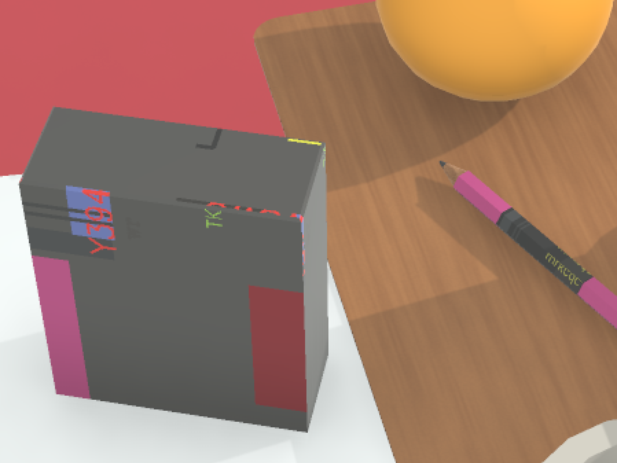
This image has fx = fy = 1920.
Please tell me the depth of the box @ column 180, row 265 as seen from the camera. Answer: around 48 centimetres
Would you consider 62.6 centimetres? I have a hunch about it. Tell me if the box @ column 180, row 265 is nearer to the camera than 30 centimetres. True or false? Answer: false
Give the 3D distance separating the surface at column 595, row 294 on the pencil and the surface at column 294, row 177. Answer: around 11.5 centimetres
